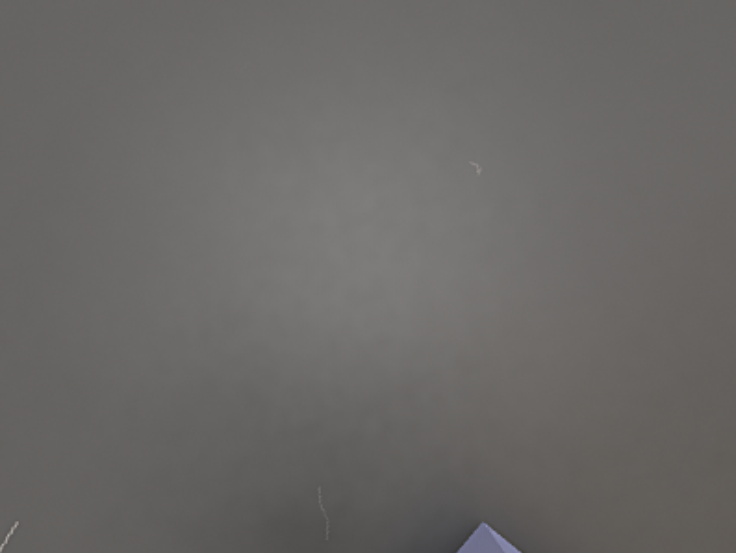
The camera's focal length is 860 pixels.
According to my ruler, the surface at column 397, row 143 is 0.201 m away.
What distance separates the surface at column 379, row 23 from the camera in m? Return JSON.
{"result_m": 0.202}

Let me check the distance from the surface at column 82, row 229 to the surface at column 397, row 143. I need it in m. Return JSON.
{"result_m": 0.076}

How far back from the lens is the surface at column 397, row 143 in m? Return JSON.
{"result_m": 0.201}

